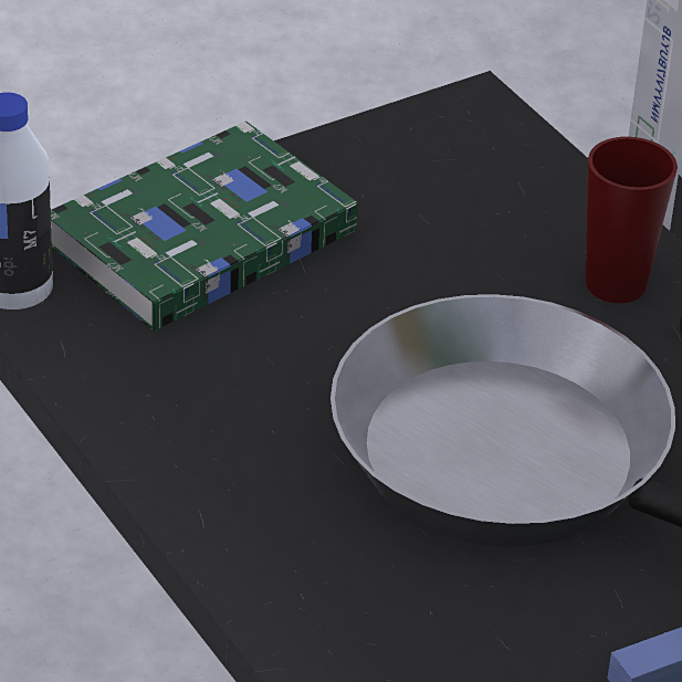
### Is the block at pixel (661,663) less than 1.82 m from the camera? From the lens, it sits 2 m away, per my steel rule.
No

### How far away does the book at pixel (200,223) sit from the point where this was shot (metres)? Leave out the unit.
2.38

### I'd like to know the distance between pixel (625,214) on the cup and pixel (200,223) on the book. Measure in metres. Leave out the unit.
0.38

